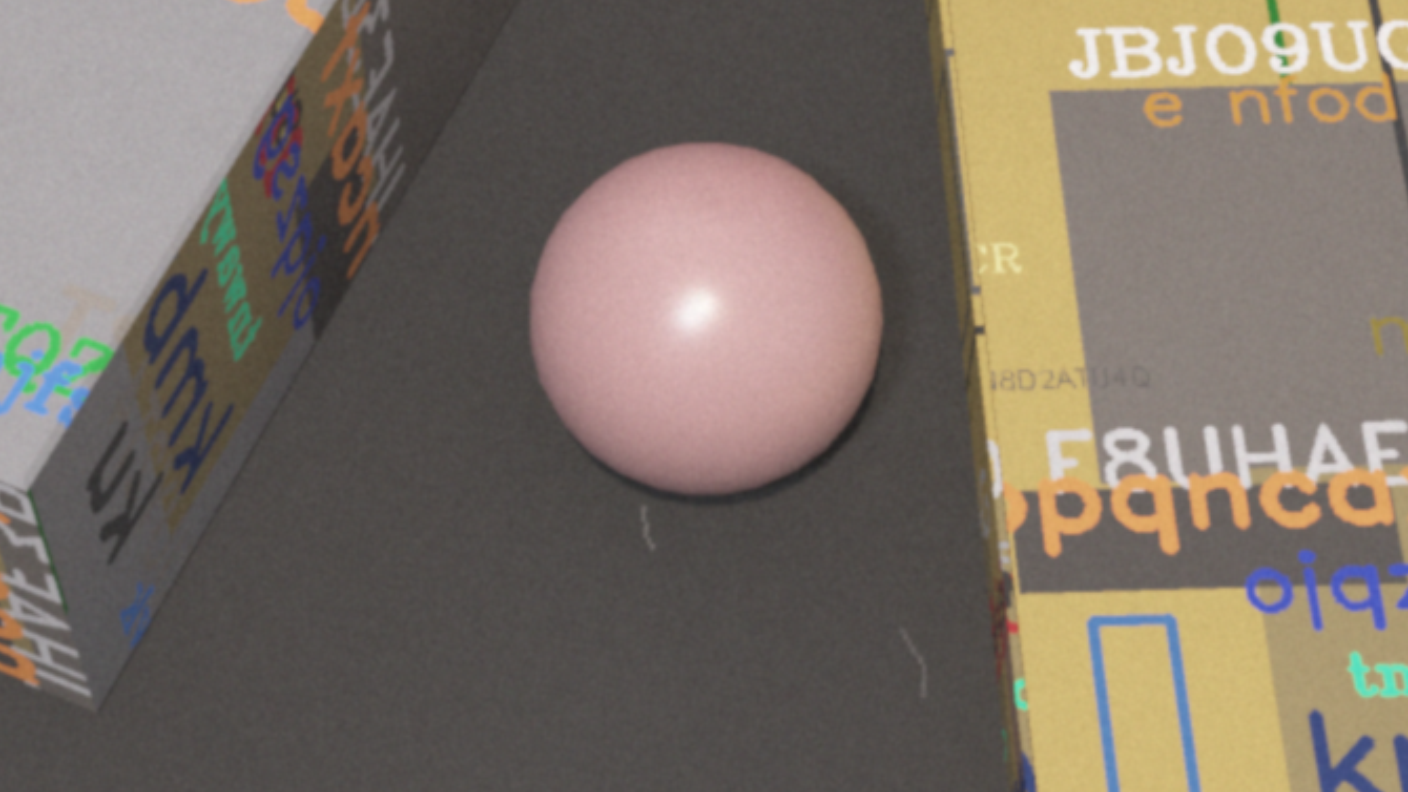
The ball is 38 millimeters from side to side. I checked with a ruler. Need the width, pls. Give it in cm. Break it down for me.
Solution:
Real span = 3.8 cm (given)
Answer: 3.8 cm
